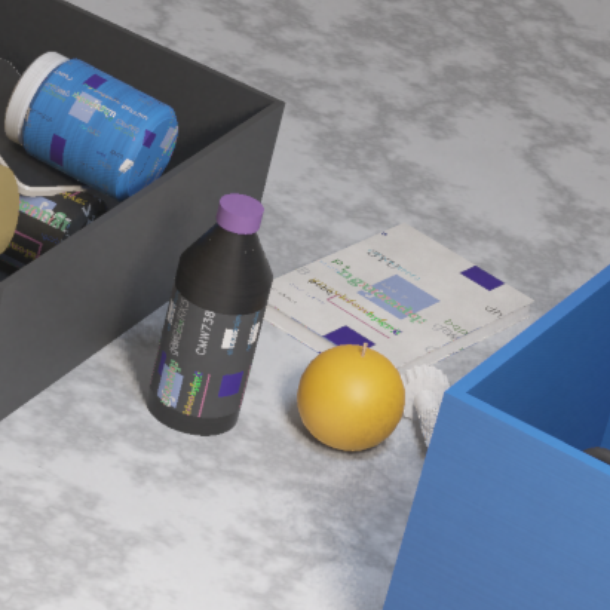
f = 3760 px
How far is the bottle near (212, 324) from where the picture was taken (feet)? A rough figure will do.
8 ft
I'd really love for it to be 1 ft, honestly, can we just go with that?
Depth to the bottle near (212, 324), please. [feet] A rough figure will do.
8 ft
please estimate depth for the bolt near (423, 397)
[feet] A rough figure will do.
9 ft
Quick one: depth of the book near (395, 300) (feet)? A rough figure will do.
9 ft
